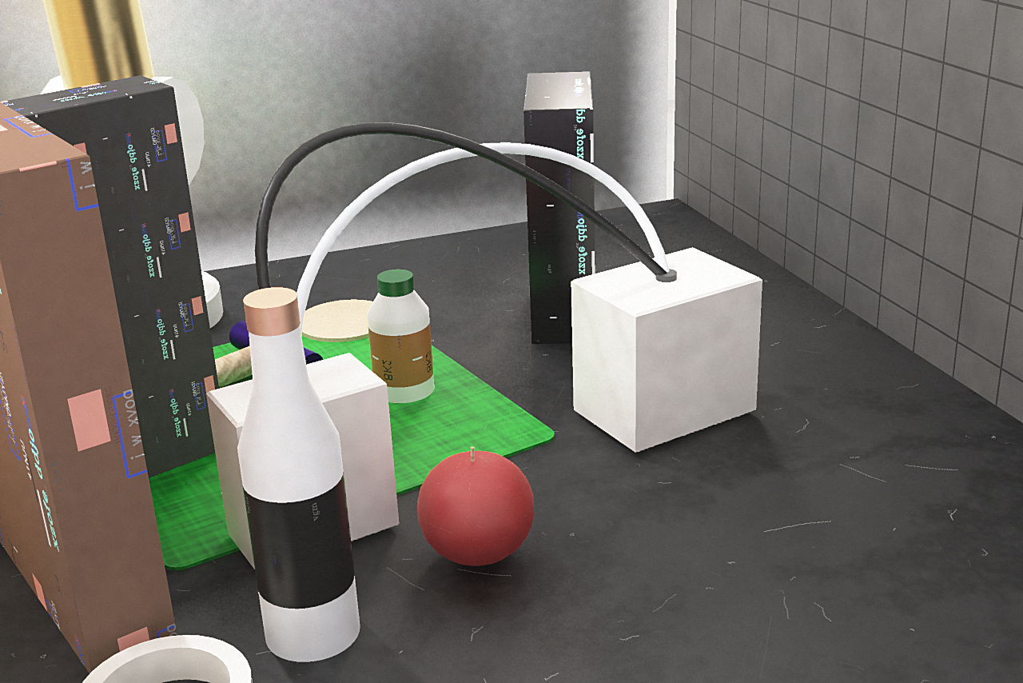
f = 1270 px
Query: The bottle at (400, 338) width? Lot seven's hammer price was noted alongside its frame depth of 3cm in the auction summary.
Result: 5.1cm
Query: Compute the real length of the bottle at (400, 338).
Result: 11.4cm
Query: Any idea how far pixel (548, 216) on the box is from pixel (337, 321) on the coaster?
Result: 24.6cm
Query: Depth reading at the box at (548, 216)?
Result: 113.9cm
